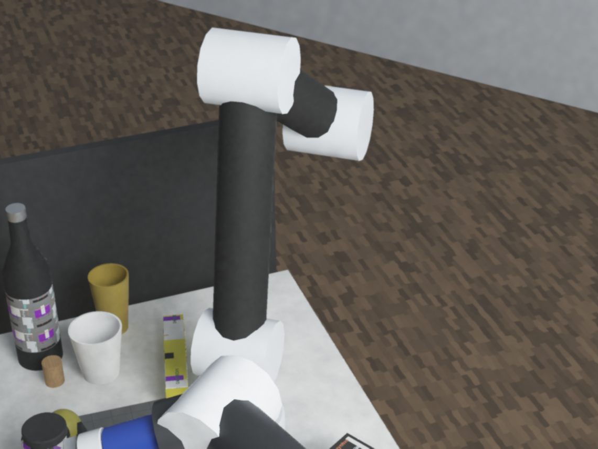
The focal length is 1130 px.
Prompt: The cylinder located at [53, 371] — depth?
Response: about 185 cm

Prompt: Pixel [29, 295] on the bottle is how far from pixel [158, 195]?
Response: about 35 cm

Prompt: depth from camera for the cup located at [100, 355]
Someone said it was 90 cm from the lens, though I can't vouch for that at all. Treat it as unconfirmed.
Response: about 183 cm

